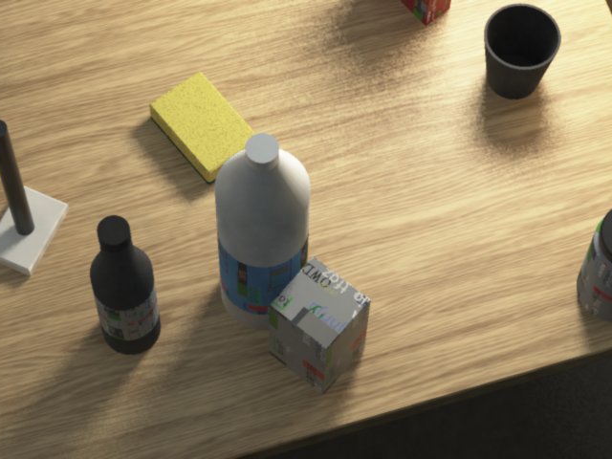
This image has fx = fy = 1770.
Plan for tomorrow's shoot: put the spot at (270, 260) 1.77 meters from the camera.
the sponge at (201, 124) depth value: 1.88 meters
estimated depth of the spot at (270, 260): 1.66 meters
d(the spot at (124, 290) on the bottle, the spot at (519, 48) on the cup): 0.56 meters
